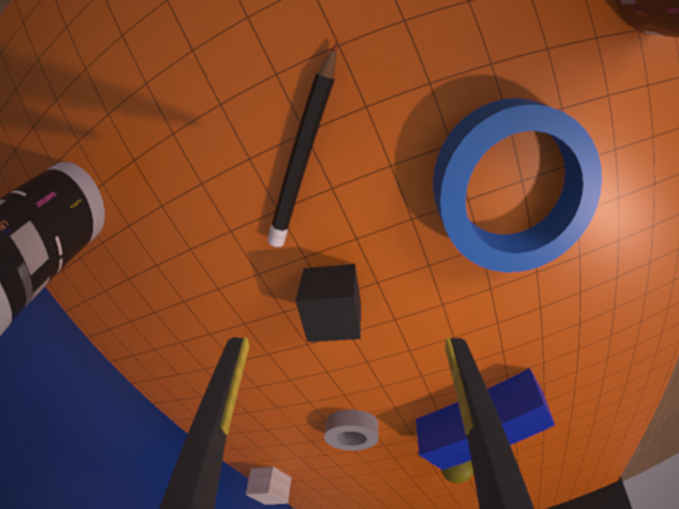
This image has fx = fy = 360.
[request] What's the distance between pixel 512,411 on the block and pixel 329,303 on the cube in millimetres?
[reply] ~202 millimeters
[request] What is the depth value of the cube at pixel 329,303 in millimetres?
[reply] Roughly 213 millimeters.
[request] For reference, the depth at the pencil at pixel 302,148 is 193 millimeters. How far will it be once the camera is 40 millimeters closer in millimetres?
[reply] That would be 153 millimeters.
